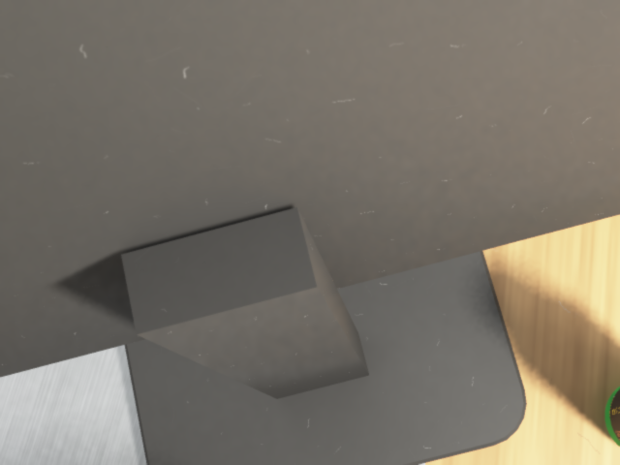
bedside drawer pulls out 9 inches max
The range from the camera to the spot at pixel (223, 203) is 10.2 inches.
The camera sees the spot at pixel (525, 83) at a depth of 9 inches.
